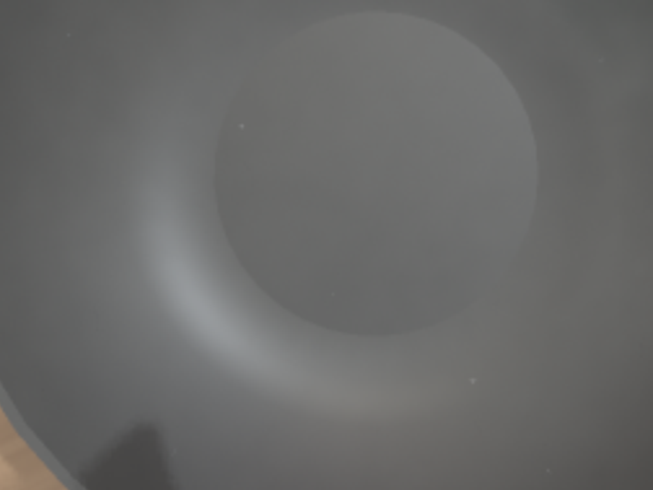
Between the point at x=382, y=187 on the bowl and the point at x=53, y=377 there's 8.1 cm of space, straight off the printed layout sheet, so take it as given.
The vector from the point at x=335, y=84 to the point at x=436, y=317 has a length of 5.7 cm.
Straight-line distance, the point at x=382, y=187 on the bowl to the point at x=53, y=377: 8.1 cm.
